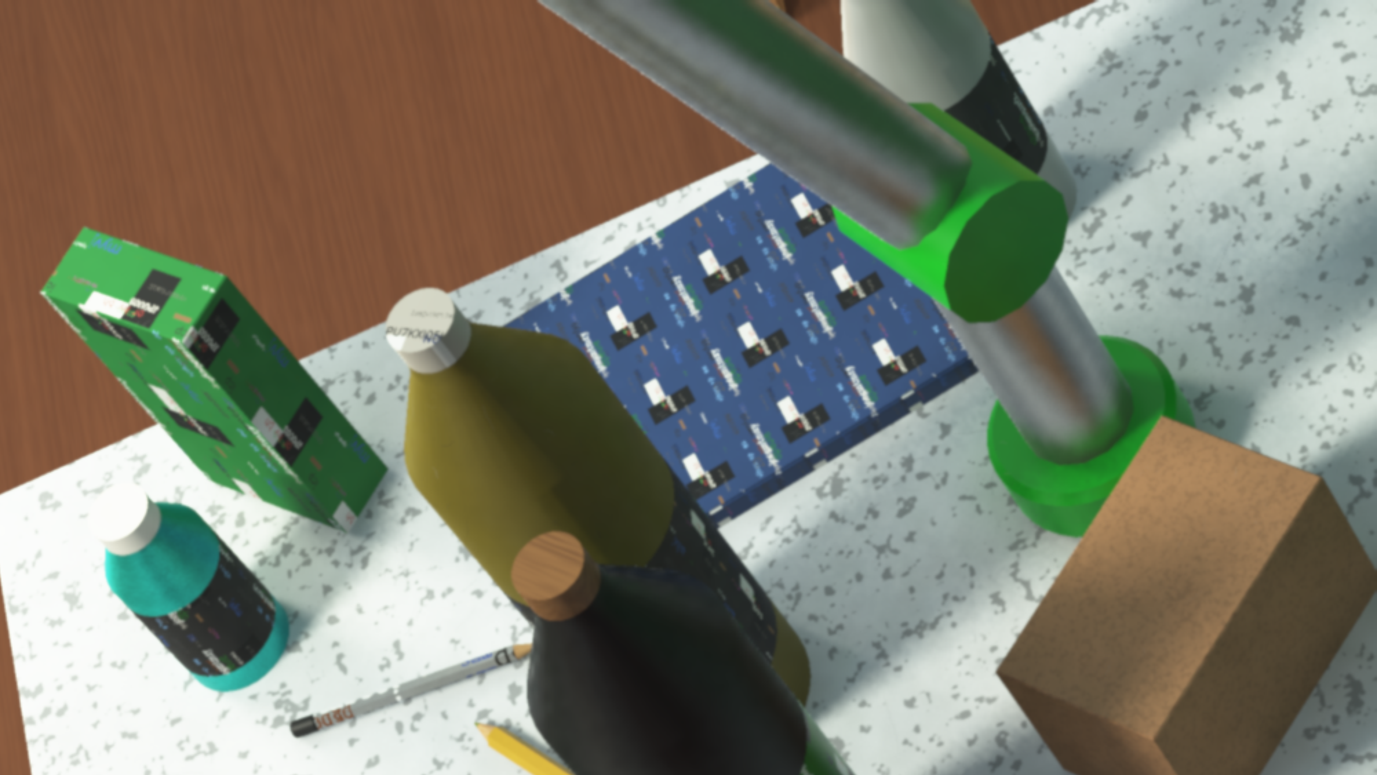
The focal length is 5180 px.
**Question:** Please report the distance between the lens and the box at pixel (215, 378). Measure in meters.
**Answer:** 2.32 m from the camera.

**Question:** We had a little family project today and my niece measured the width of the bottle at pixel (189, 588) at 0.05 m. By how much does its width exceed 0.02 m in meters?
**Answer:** It works out to 0.03 m.

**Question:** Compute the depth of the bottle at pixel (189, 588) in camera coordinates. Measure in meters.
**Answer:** That's 2.28 m.

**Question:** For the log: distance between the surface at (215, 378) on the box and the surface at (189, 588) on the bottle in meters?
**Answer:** Straight line: 0.09 m.

